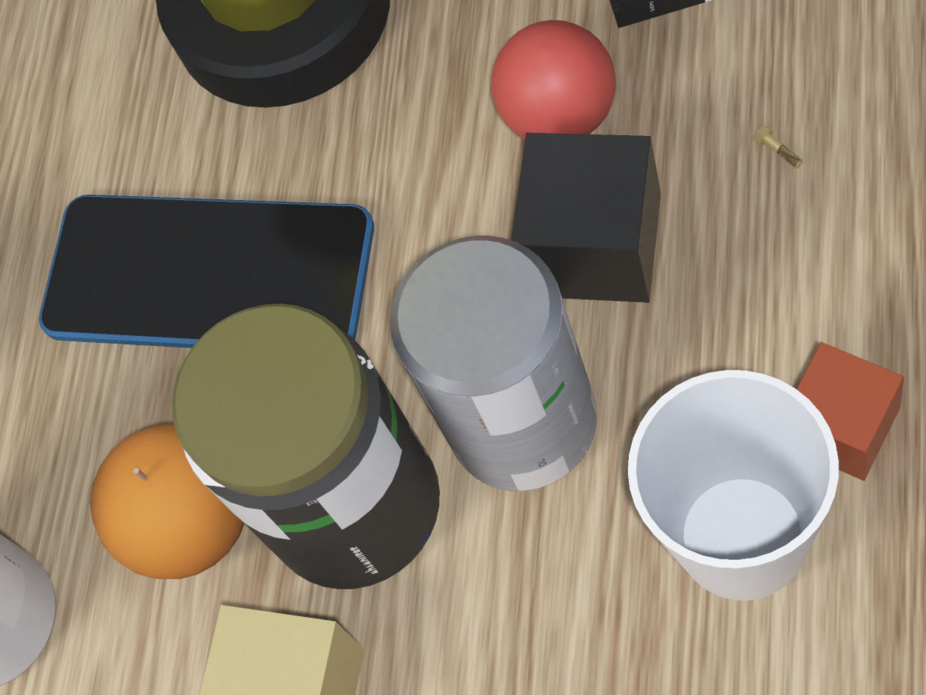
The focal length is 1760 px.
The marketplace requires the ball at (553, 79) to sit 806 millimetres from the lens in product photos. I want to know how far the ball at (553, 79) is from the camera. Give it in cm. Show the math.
Real size: about 5.5 cm
Edge pixels: (491, 83), (614, 73)
Size in pixels = sqrt((614 - 491)^2 + (83 - 73)^2) = 123 px
Depth = focal length * real size / size in pixels = 1760 * 5.5 / 123 = 78.7 cm
